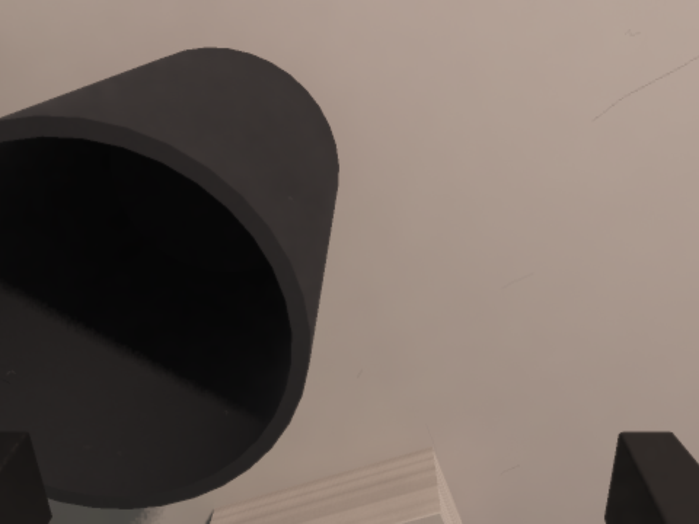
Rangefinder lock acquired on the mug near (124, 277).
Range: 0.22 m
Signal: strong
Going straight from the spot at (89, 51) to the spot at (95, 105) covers 0.12 m.
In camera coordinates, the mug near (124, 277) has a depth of 0.22 m.
